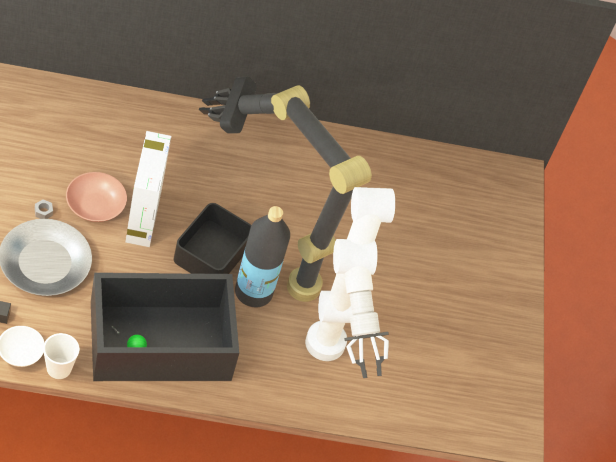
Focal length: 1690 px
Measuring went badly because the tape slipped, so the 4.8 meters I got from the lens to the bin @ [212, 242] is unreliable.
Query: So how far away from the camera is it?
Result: About 3.9 meters
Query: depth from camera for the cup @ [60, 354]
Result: About 3.6 meters
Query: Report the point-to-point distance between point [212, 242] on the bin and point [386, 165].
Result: About 0.5 meters
